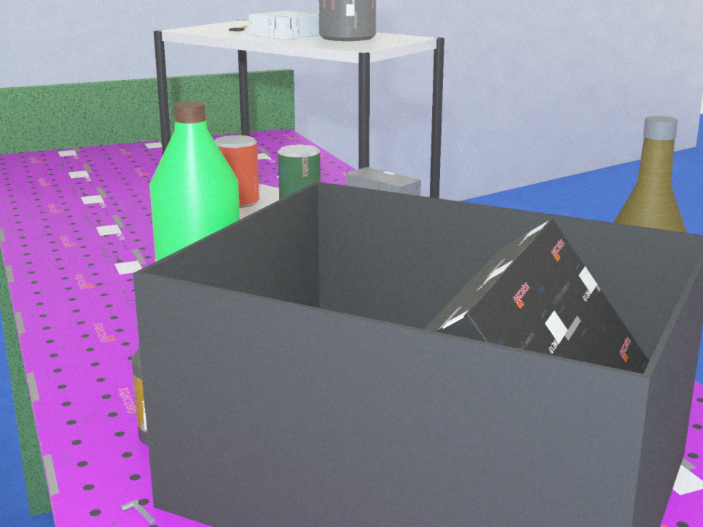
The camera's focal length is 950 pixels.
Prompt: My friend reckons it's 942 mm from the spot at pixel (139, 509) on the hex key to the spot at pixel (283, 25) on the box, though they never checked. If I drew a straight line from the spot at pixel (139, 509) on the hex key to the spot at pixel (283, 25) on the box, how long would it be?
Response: Estimated: 818 mm.

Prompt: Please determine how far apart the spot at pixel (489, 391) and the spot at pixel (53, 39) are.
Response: About 3093 mm, straight-line.

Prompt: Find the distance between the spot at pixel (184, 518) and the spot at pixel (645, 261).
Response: It's about 469 mm.

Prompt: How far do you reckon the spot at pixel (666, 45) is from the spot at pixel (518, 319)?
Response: It comes to 5164 mm.

